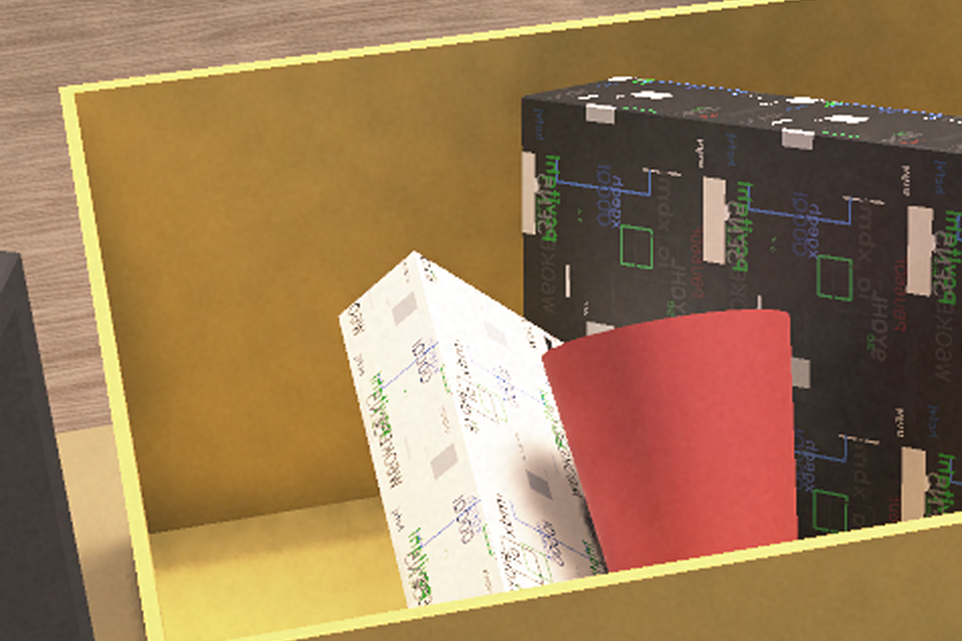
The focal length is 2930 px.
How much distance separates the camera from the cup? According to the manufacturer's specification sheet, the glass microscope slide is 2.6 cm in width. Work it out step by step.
Actual size ~ 7.1 cm
Edge pixels: (573, 457), (792, 419)
Apparent size = sqrt((792 - 573)**2 + (457 - 419)**2) = 222 px
Distance from the camera = focal length * actual size / apparent size = 2930 * 7.1 / 222 = 93.7 cm
